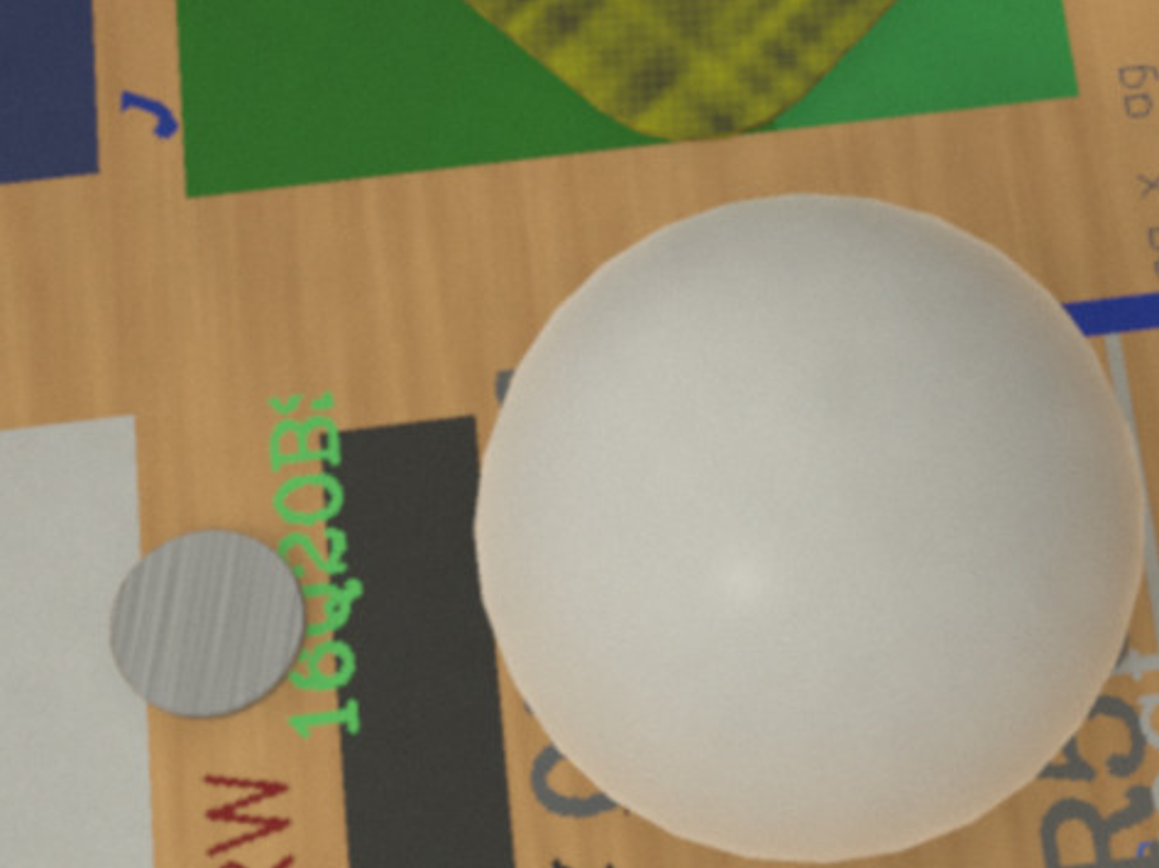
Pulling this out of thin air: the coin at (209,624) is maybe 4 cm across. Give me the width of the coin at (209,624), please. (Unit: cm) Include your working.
Depth ≈ 25.6 cm
Opposite edges: (139, 694), (277, 556)
Size in the image = √((277 - 139)² + (694 - 556)²) = 195 px
Focal length ≈ 2650 px
True size = depth · size in the image / focal length = 25.6 · 195 / 2650 = 1.9 cm
